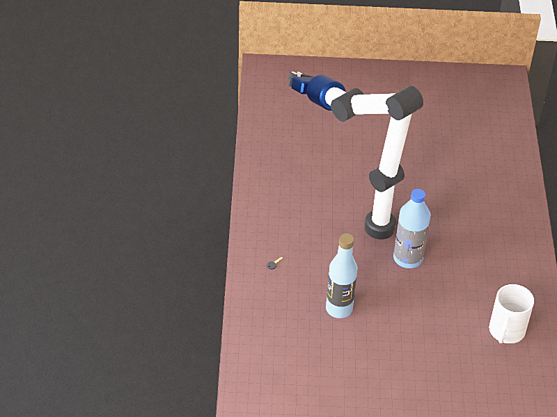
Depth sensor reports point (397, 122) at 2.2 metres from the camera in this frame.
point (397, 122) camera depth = 2.2 metres.
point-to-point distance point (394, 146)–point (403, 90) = 0.1 metres.
